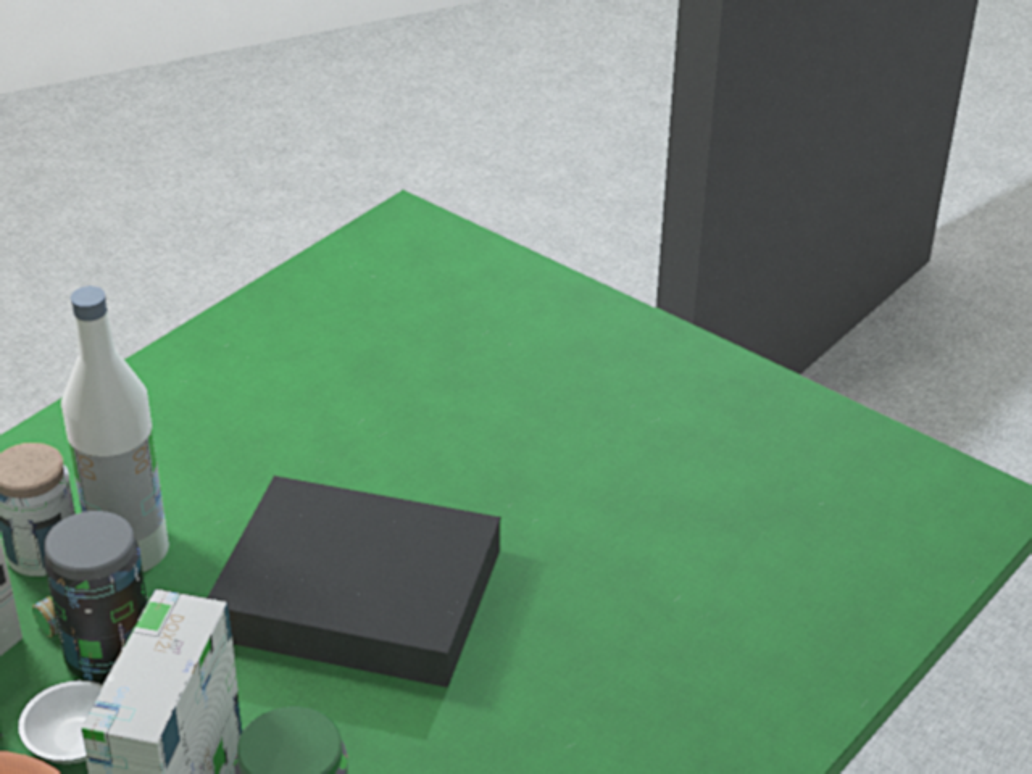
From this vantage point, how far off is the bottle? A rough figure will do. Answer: 1.6 m
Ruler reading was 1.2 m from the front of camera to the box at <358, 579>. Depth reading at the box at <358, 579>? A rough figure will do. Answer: 1.2 m
